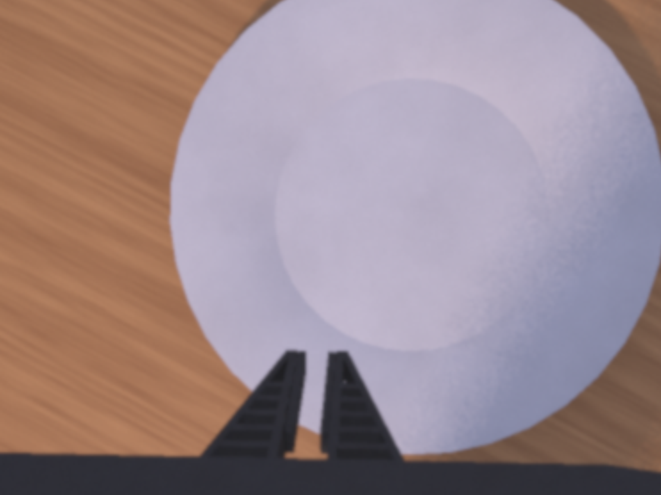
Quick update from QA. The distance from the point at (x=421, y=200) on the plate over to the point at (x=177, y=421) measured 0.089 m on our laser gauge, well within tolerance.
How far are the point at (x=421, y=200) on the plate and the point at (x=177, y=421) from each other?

0.089 m

